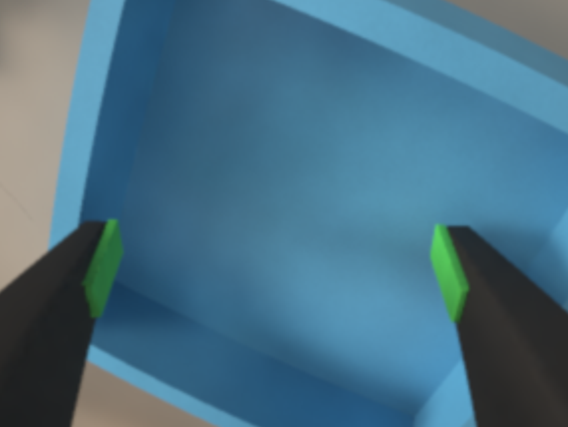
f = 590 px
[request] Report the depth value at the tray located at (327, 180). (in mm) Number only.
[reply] 126
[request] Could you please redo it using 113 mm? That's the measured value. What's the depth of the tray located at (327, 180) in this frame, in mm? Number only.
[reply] 113
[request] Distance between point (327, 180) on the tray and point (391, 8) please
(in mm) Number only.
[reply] 44
